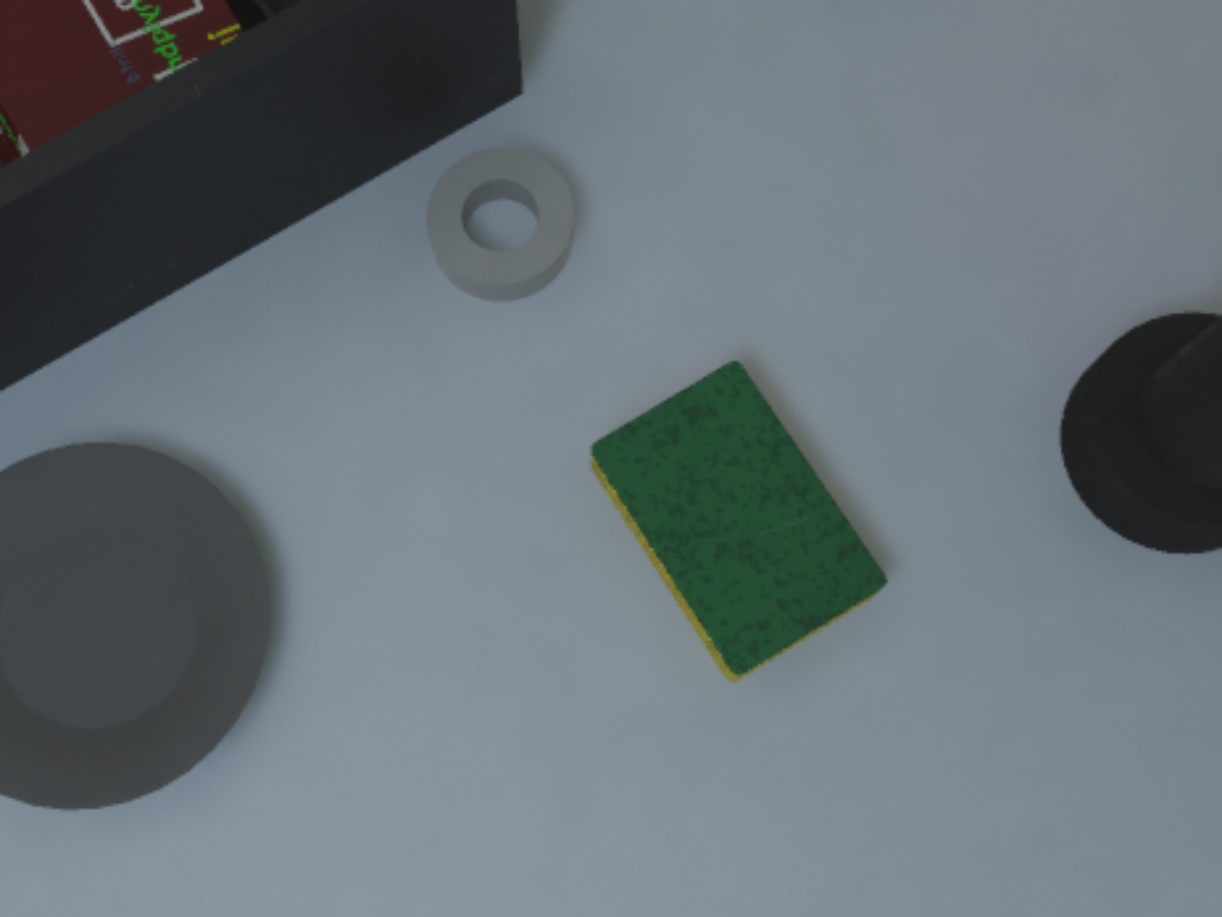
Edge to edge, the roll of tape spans 60 mm.
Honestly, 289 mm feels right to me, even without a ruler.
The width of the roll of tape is 60 mm.
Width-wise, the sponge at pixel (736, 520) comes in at 71 mm.
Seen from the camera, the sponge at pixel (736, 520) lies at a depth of 568 mm.
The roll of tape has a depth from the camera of 618 mm.
